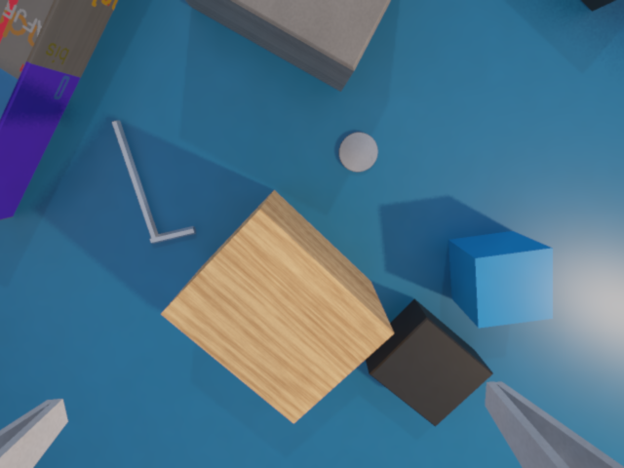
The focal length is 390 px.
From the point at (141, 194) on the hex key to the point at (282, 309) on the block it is 95 millimetres.
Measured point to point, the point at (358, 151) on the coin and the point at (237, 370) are 110 millimetres apart.
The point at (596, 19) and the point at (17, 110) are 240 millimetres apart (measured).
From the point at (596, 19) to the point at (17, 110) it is 240 millimetres.
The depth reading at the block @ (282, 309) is 138 millimetres.
